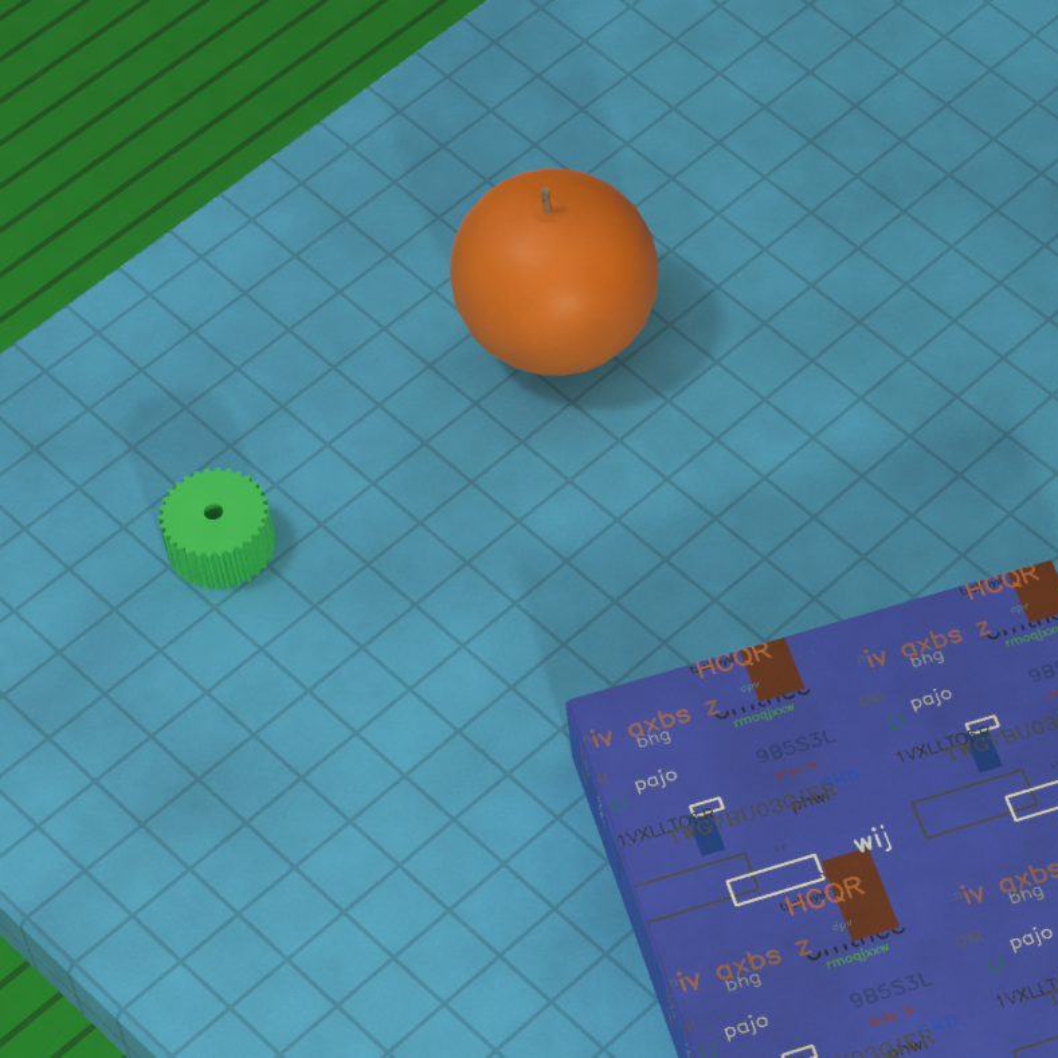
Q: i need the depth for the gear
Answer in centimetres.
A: 119.5
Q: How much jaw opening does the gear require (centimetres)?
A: 3.3
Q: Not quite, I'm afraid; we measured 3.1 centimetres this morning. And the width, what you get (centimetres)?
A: 3.1
